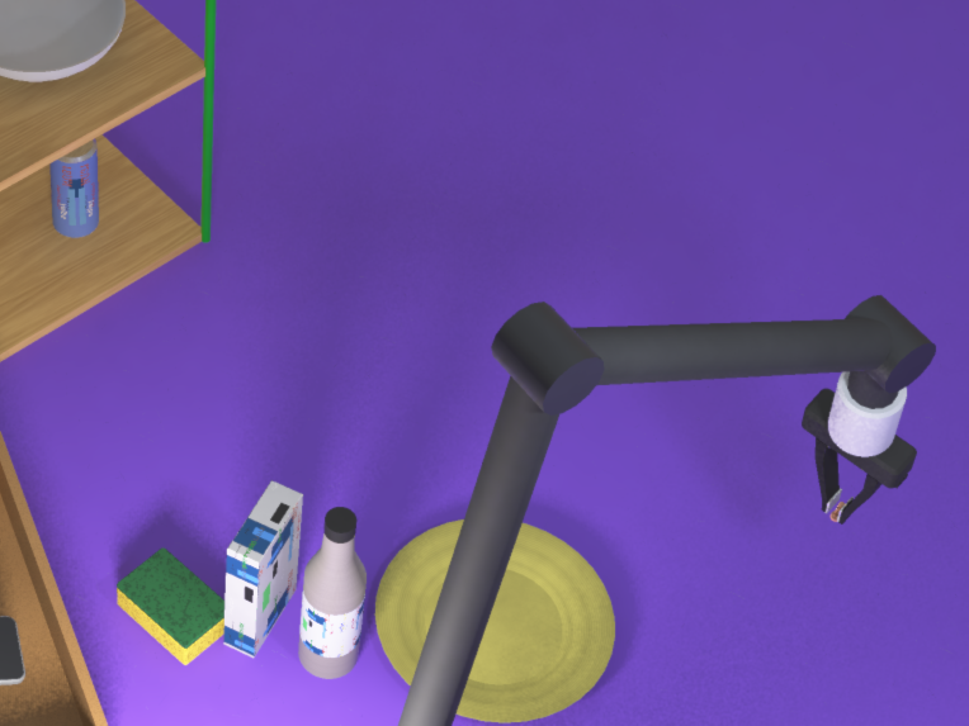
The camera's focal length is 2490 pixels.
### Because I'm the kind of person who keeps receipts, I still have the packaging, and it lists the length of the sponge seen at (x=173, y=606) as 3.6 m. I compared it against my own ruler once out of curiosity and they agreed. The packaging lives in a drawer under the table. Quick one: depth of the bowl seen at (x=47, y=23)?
2.7 m.

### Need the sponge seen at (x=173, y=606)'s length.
Roughly 0.1 m. The 3.6 m figure must have the wrong number or unit.

